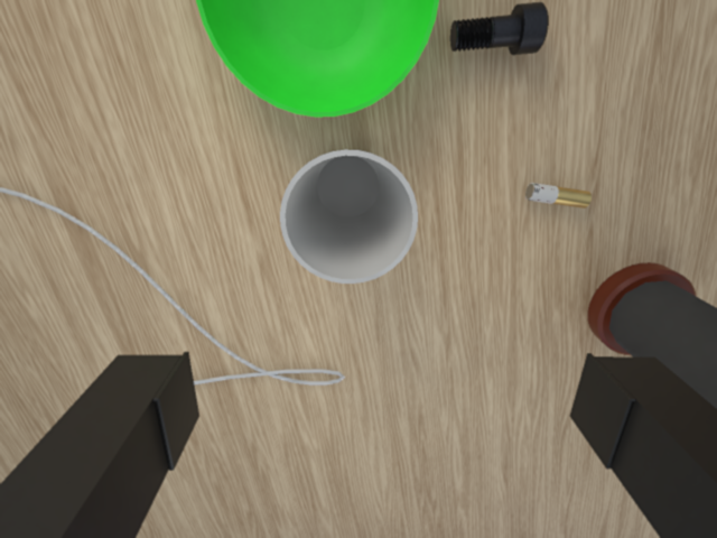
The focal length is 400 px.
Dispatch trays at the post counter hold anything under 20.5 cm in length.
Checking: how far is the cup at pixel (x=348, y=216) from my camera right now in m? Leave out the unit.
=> 0.341
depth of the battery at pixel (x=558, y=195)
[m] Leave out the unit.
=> 0.329
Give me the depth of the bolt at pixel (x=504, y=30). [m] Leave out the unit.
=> 0.273
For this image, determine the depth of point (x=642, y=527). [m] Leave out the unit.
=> 0.513
